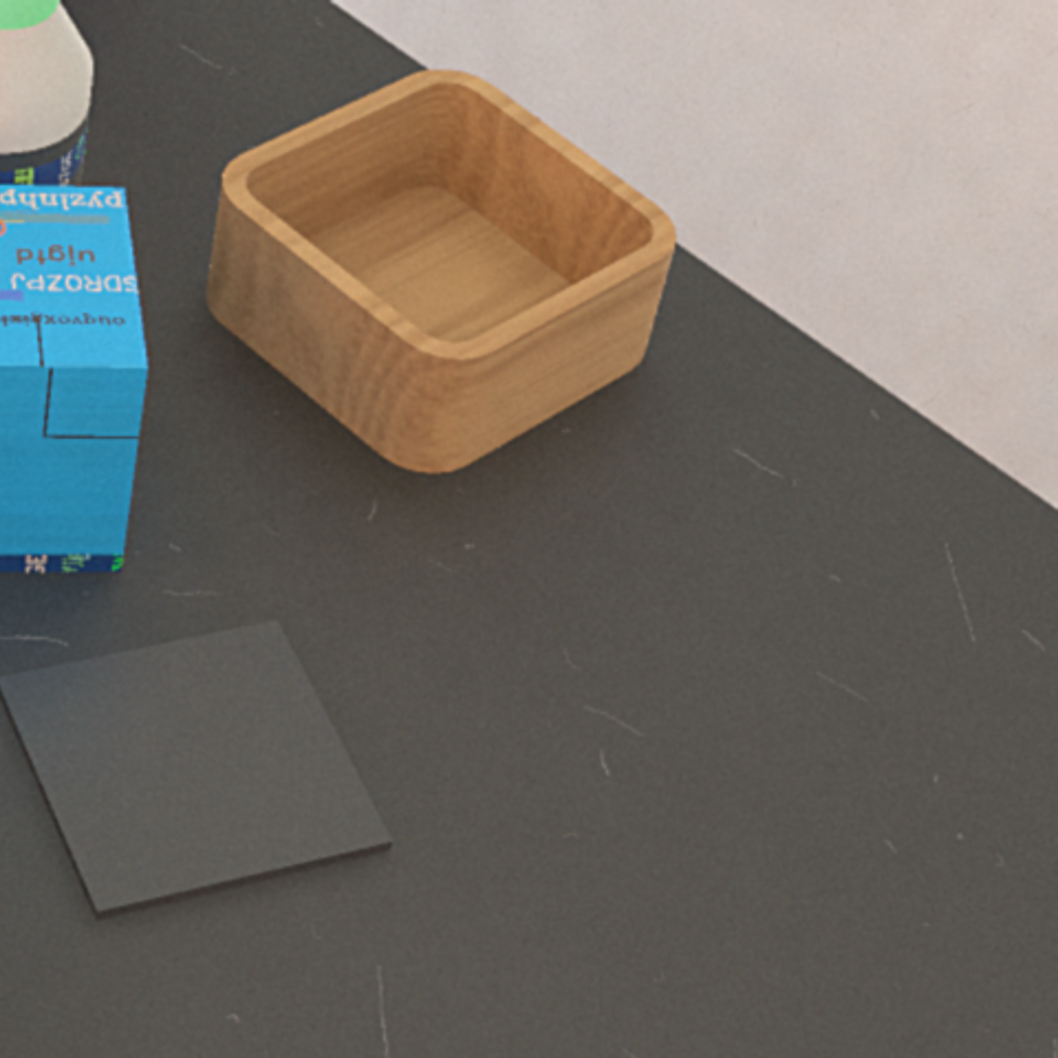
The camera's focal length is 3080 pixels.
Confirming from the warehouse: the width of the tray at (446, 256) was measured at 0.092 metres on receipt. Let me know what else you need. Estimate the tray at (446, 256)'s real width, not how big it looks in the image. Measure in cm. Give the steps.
True span: about 9.2 cm (from the question)
No estimate is needed, so the answer is 9.2 cm.
